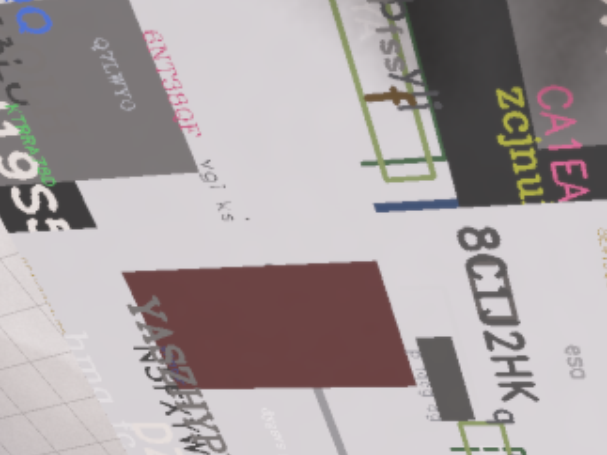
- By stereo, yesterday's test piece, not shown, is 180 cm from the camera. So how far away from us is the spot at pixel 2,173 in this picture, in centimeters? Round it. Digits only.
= 20
